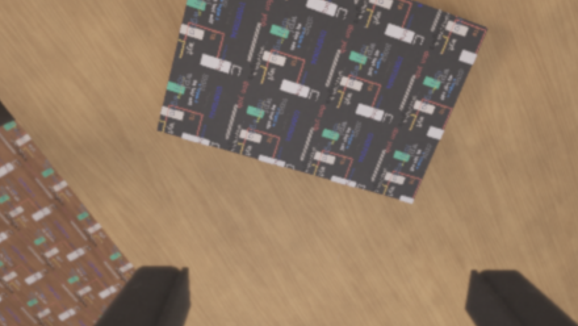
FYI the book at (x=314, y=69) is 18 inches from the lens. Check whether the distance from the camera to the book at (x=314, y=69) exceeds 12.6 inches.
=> yes
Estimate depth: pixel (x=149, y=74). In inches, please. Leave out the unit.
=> 19.1
